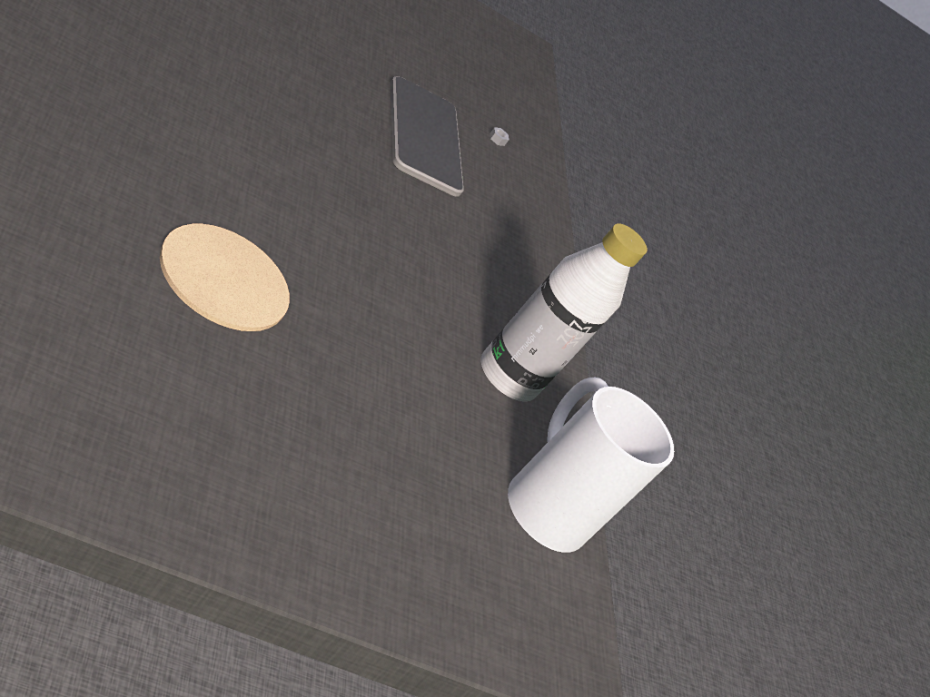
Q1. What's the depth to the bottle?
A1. 961 millimeters

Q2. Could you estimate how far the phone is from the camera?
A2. 1188 millimeters

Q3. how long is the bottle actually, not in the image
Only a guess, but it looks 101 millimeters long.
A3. 159 millimeters

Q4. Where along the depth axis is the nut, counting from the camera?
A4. 1271 millimeters

